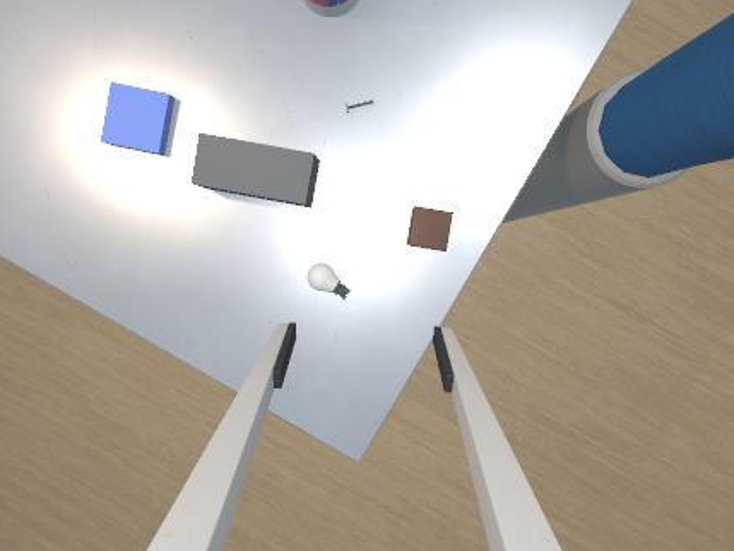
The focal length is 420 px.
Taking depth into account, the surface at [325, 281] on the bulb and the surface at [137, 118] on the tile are 0.201 meters apart.
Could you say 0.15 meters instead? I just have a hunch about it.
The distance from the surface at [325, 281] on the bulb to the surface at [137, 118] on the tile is 0.201 meters.
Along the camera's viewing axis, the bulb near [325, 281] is 0.33 meters out.
